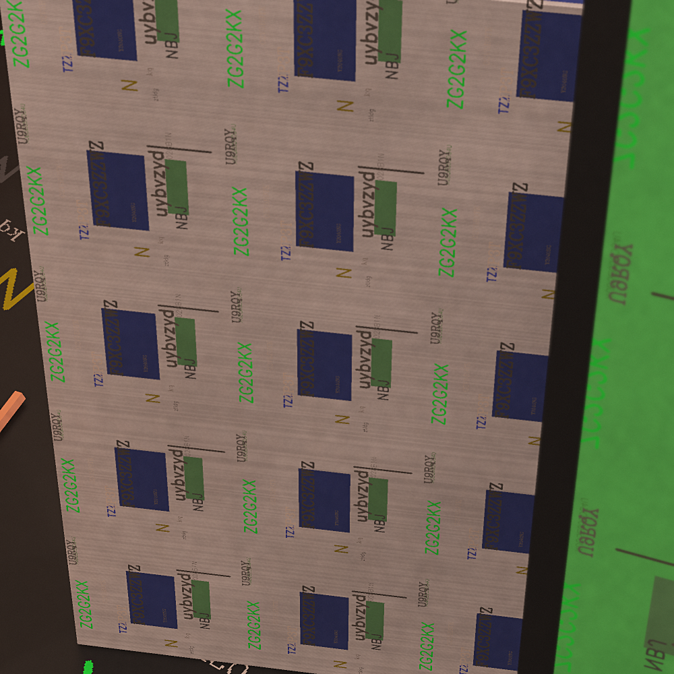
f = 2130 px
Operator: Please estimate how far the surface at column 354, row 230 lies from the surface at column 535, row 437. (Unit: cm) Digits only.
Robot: 9.6
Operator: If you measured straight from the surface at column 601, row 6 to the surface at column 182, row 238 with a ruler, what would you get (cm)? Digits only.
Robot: 26.5
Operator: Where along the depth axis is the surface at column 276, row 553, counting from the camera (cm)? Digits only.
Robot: 72
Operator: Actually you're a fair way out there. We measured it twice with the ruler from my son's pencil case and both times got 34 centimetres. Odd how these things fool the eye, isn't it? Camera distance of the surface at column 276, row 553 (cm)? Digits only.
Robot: 34
